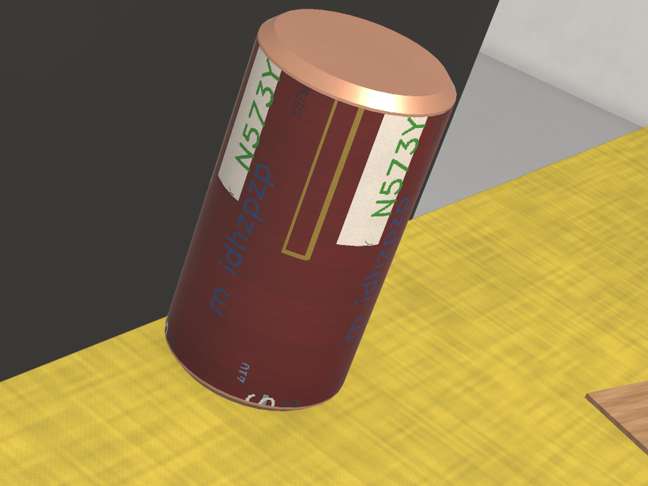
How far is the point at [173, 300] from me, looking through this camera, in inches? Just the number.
20
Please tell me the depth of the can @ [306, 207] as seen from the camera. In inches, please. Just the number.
18
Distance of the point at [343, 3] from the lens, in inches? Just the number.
38.1
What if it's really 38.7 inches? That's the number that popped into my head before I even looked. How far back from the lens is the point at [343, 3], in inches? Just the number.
38.1
